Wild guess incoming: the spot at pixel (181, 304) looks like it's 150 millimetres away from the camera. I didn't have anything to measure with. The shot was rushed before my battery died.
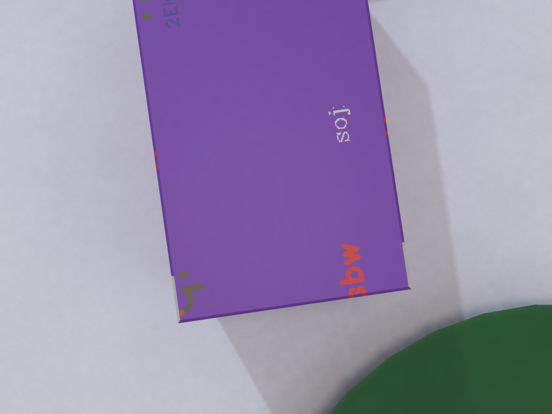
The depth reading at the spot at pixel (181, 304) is 201 millimetres.
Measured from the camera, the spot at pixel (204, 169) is 202 millimetres away.
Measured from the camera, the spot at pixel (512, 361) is 266 millimetres away.
